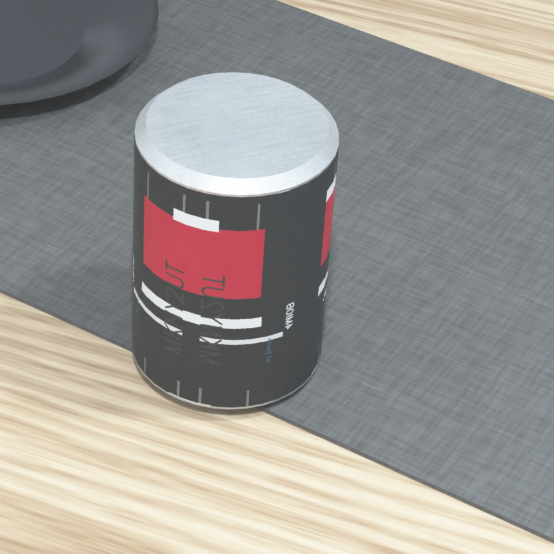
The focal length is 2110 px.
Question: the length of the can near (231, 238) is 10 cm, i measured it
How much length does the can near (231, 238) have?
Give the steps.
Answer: Actual size = 10.0 cm (your figure)
There's nothing to calculate: the length is 10.0 cm.
